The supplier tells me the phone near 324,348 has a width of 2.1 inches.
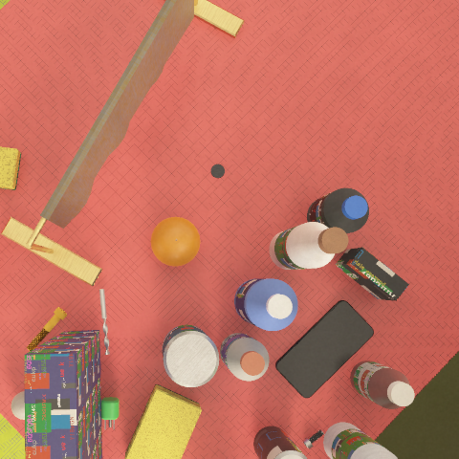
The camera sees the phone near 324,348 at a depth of 26 inches.
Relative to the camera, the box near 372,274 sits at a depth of 24.5 inches.
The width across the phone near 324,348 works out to 2.1 inches.
